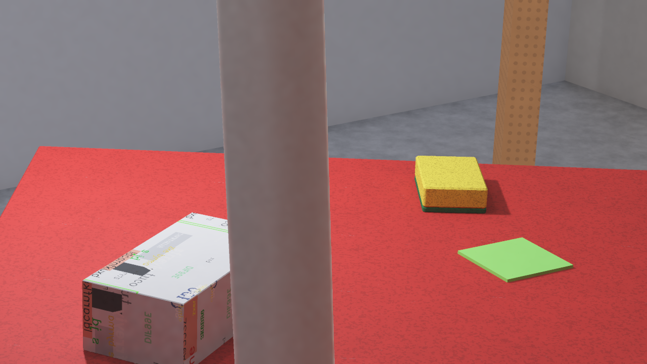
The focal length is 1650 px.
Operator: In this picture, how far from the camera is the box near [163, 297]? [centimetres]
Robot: 147.3 cm
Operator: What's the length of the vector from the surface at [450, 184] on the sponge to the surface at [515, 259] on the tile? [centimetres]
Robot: 16.7 cm
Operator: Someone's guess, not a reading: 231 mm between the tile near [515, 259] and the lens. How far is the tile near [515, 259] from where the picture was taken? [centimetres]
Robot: 176.6 cm
